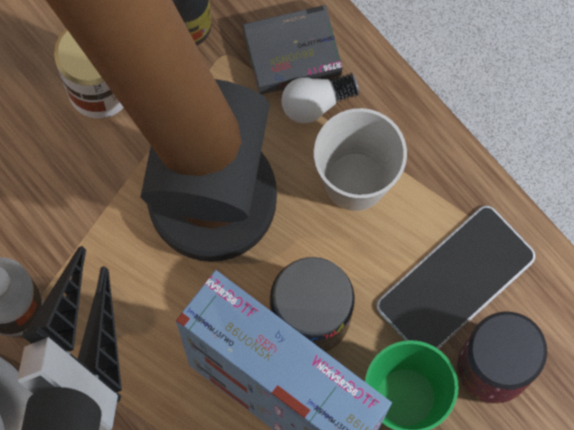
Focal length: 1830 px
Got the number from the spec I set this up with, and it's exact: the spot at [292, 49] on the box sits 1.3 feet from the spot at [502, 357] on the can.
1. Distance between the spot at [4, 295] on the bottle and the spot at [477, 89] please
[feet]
3.5 feet
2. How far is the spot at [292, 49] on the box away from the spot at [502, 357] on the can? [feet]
1.3 feet
